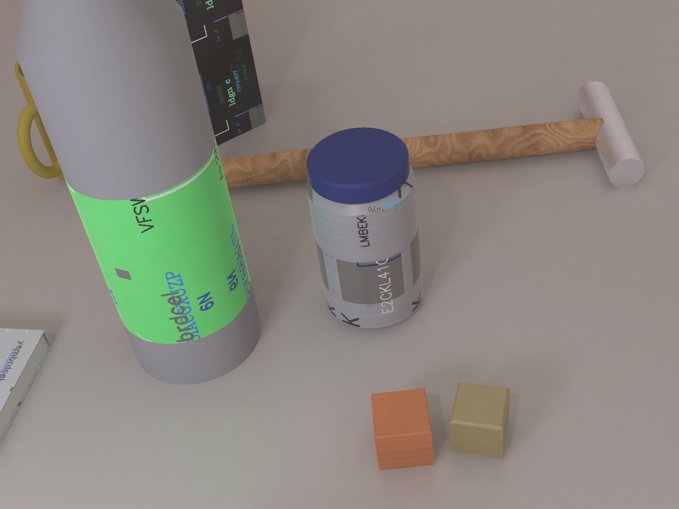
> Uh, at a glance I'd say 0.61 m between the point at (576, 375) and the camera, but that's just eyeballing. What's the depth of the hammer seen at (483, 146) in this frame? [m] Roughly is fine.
0.71 m
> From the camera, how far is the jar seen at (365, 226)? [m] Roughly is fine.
0.54 m
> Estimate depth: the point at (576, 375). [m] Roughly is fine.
0.56 m
